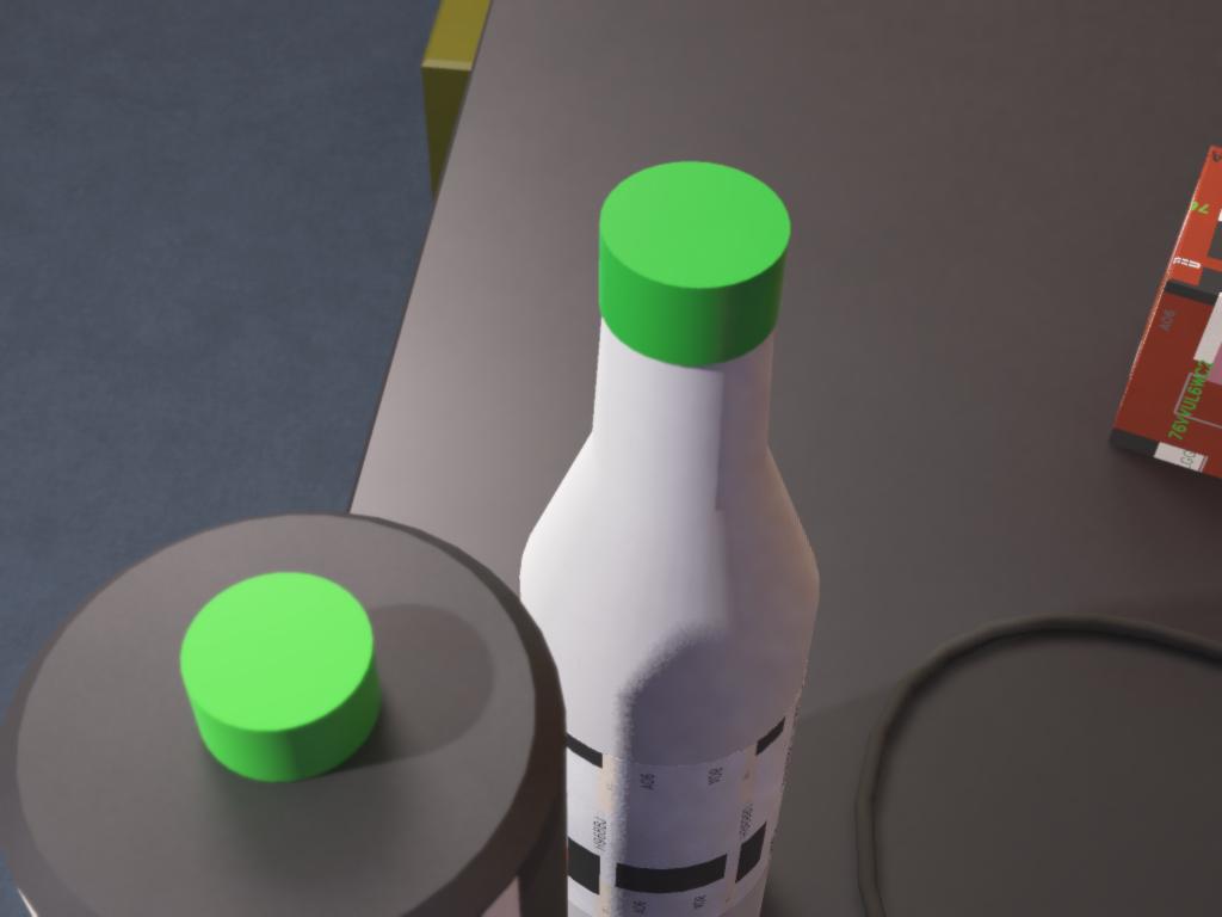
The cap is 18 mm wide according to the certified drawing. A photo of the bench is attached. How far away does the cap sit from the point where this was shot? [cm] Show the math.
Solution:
Physical span = 1.8 cm (your figure)
Edge pixels: (192, 706), (373, 648)
Apparent span = √((373 − 192)² + (706 − 648)²) = 190 px
Focal length ≈ 1650 px
Distance = focal length × physical span ÷ apparent span = 1650 × 1.8 ÷ 190 = 15.6 cm
